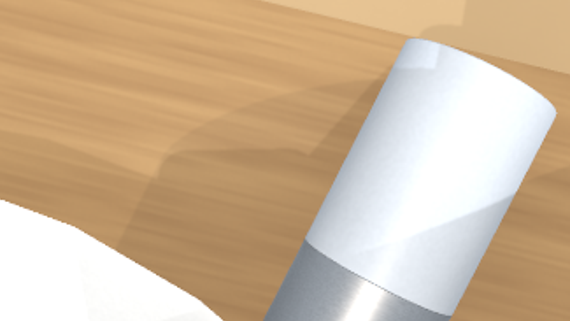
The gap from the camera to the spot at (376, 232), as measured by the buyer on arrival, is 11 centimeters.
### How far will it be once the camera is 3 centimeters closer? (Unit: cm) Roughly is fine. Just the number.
8

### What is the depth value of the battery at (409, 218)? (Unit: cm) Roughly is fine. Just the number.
11

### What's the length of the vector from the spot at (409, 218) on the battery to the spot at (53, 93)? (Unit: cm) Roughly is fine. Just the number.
7

